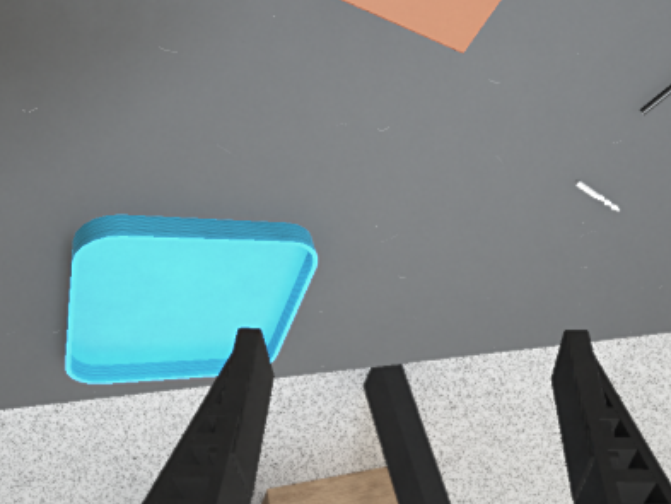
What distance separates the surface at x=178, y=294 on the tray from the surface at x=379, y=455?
As the crow flies, the surface at x=178, y=294 on the tray to the surface at x=379, y=455 is 2439 mm.
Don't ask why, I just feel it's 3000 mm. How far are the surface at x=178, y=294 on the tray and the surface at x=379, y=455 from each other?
From the surface at x=178, y=294 on the tray to the surface at x=379, y=455 it is 2439 mm.
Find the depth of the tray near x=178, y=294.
The tray near x=178, y=294 has a depth from the camera of 452 mm.
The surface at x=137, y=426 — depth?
Along the camera's viewing axis, the surface at x=137, y=426 is 2010 mm out.
